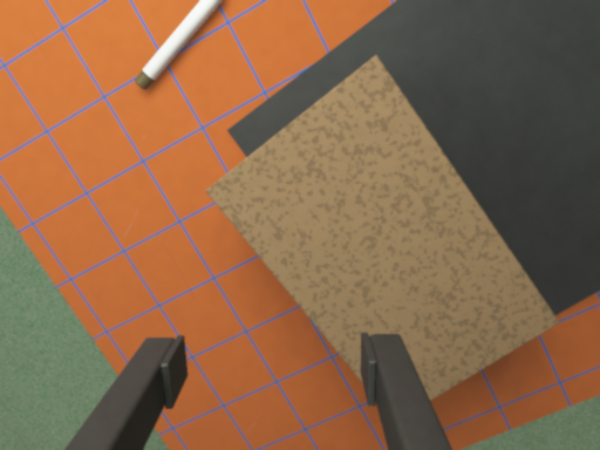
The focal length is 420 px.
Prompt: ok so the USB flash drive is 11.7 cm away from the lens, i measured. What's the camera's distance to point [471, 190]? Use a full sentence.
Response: Along the camera's viewing axis, point [471, 190] is 31 cm out.

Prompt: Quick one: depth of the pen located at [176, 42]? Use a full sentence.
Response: The distance from the camera to the pen located at [176, 42] is 28.7 cm.

